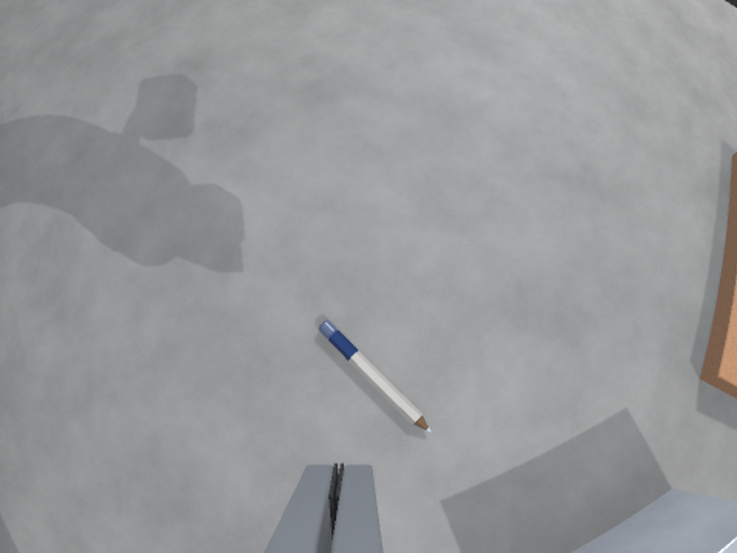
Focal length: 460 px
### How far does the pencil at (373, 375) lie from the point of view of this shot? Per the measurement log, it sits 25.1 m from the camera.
That 25.1 m doesn't fit this picture. I'd estimate 25.1 centimetres.

